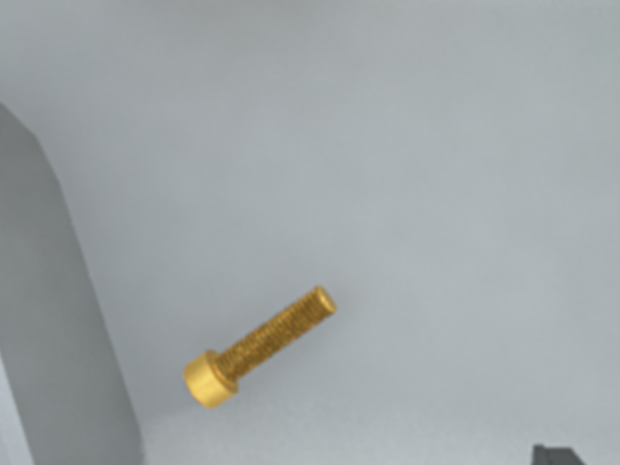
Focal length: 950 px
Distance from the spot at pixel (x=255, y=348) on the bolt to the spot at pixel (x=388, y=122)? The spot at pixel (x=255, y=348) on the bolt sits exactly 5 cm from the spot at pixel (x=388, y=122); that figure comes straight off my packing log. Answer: 5 cm
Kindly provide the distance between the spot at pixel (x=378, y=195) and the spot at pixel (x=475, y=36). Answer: 4 cm
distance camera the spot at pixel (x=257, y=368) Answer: 19 cm
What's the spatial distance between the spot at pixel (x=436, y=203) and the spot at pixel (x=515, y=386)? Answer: 4 cm
